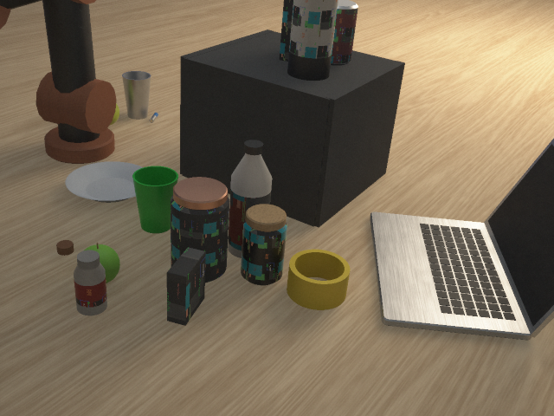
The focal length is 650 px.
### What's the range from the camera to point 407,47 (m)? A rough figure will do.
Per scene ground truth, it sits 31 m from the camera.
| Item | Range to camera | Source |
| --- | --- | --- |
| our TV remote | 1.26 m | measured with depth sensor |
That 31 m doesn't fit this picture. I'd estimate 2.33 m.

